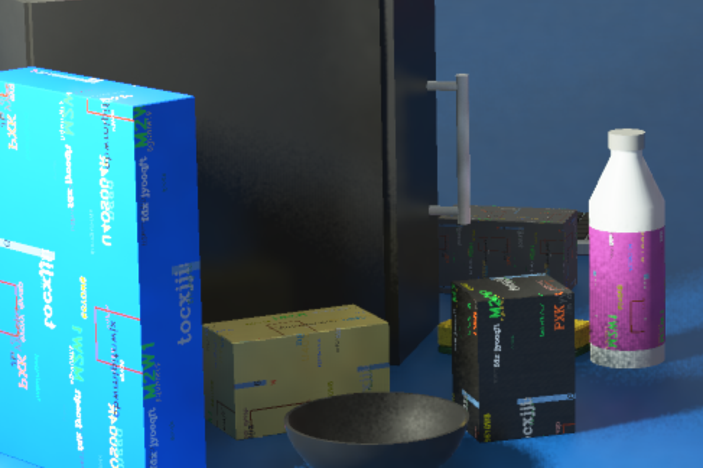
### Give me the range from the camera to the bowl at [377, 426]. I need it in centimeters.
About 210 centimeters from the camera.

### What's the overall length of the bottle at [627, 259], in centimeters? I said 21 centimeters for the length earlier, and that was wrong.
I'd put the bottle at [627, 259] at 20 centimeters.

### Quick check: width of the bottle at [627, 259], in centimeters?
Close to 6 centimeters.

